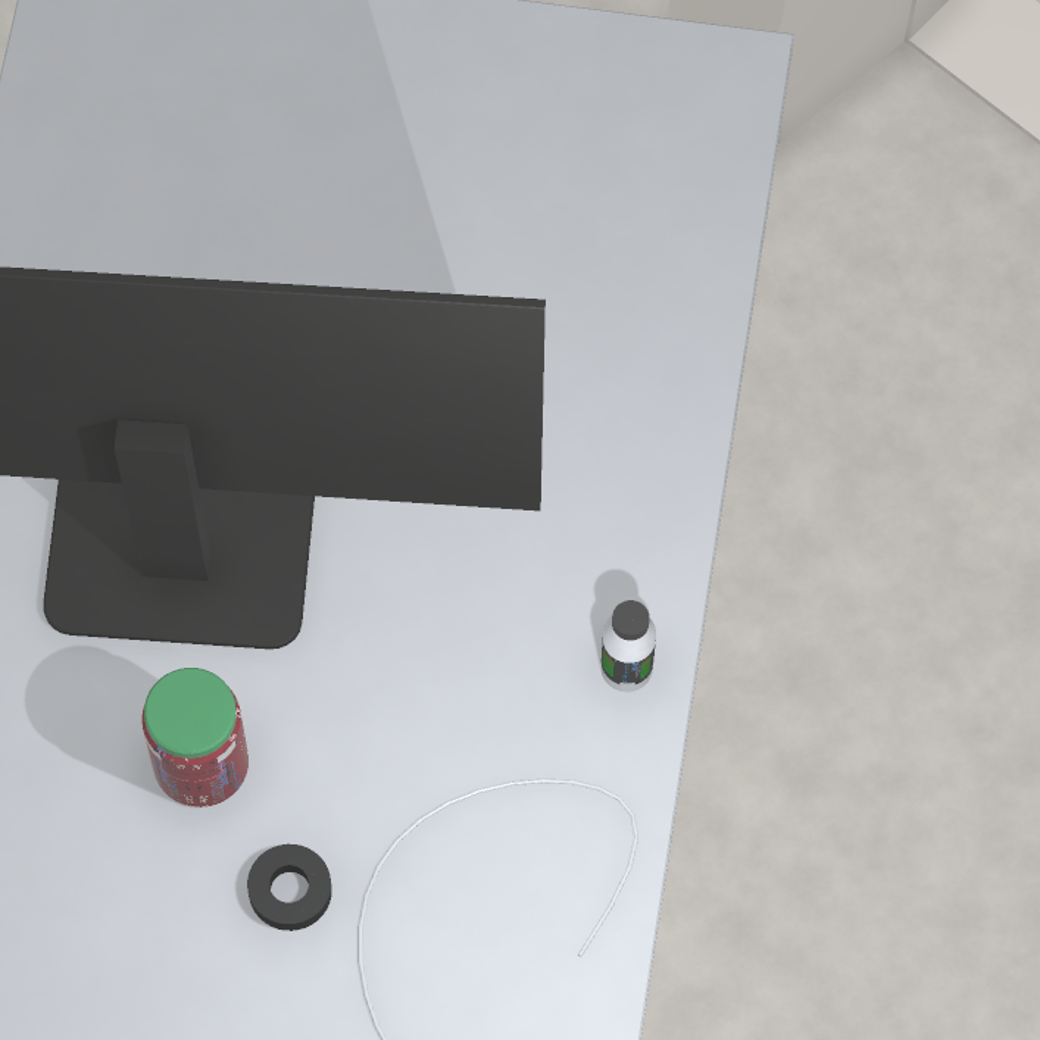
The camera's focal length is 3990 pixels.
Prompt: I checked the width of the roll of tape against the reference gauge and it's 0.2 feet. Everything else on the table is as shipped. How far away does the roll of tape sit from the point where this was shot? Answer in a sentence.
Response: The camera sees the roll of tape at a depth of 9.5 feet.

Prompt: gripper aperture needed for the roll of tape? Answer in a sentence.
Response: The roll of tape measures 0.2 feet across.

